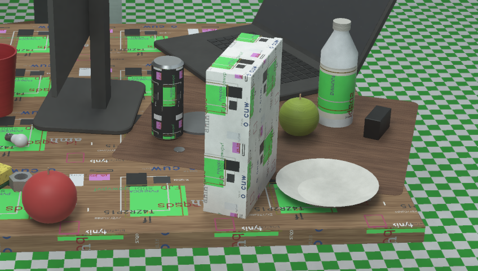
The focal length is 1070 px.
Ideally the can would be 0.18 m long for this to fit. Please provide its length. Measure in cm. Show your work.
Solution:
Depth ≈ 176.3 cm
Opposite edges: (167, 56), (167, 140)
Size in the image = 140 - 56 = 84 px
Actual size = depth * size in the image / focal length = 176.3 * 84 / 1070 = 13.8 cm
